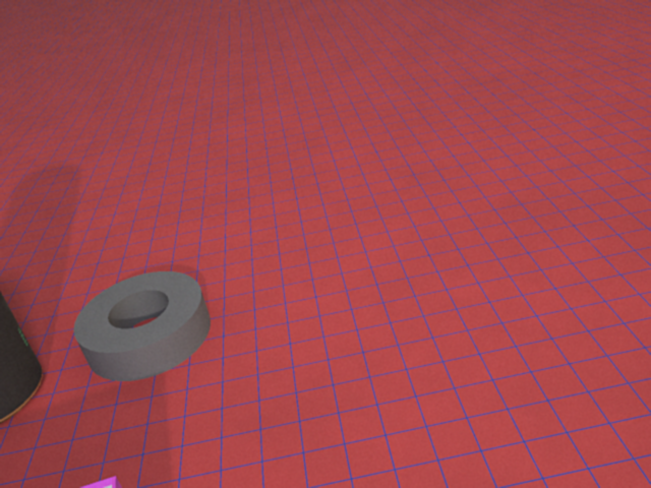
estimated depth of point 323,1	101.2 cm
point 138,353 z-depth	29.9 cm
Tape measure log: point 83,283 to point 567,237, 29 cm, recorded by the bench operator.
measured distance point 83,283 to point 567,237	29 cm
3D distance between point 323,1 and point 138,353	83.7 cm
